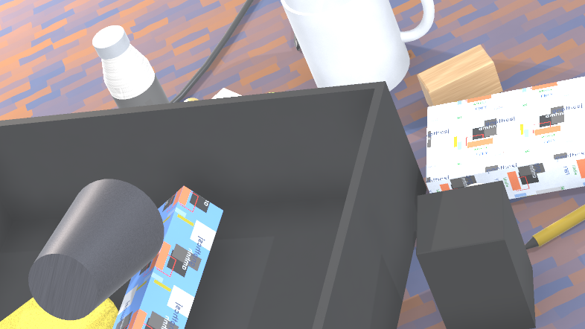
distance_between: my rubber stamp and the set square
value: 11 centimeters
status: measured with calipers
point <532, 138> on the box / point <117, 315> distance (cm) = 36
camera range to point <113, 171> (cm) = 133
